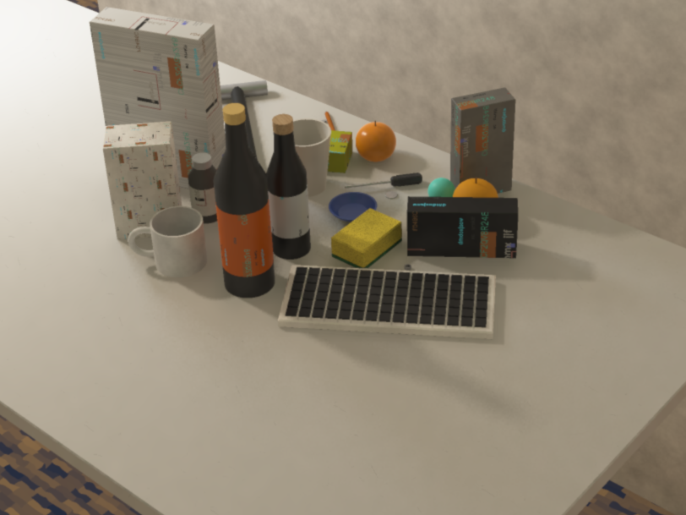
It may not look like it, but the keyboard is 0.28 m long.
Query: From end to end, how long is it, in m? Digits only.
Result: 0.28
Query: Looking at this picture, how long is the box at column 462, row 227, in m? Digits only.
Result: 0.15
